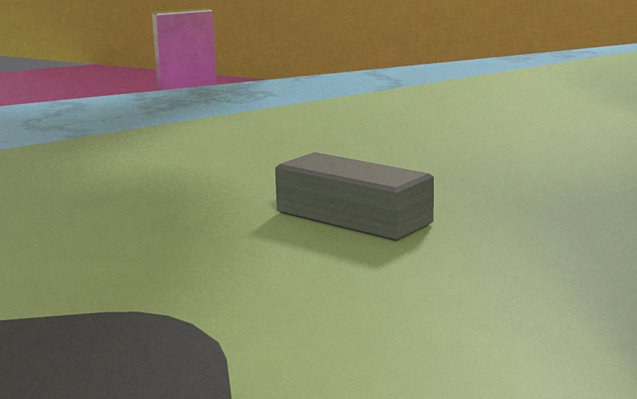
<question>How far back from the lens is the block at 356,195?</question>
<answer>about 28.2 cm</answer>
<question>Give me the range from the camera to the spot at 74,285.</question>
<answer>about 25.3 cm</answer>
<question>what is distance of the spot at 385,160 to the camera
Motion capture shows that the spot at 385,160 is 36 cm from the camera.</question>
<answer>36 cm</answer>
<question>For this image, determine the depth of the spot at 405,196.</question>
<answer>about 27.6 cm</answer>
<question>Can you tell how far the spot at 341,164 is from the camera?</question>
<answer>about 29.7 cm</answer>
